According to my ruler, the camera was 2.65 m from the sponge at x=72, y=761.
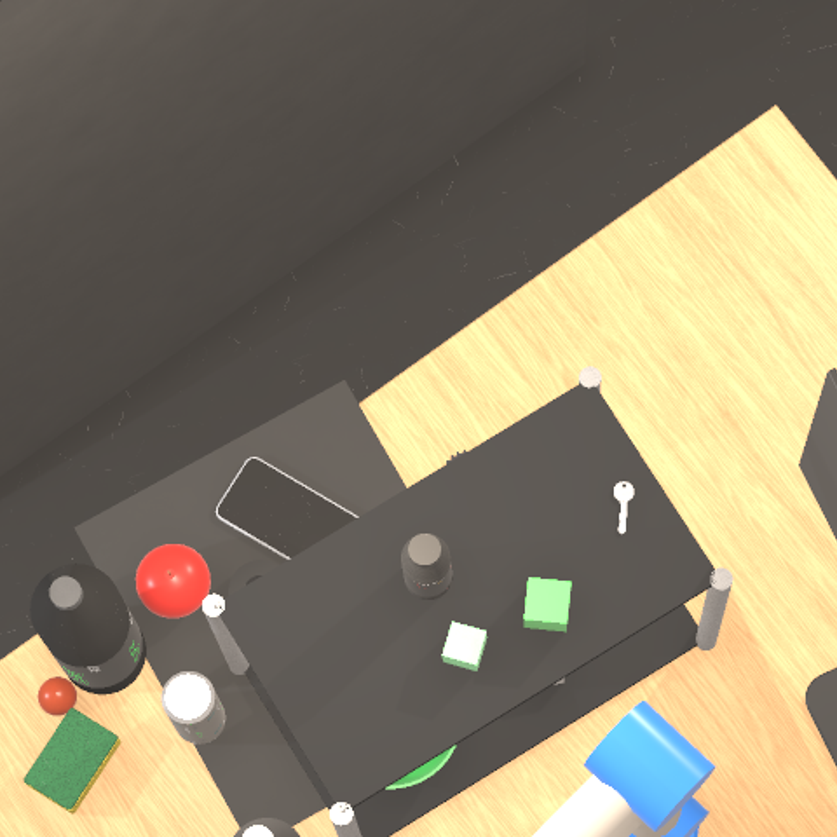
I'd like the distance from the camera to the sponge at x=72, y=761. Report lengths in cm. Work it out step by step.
Distance from the camera = 265.0 cm (given)
So the depth is 265.0 cm.
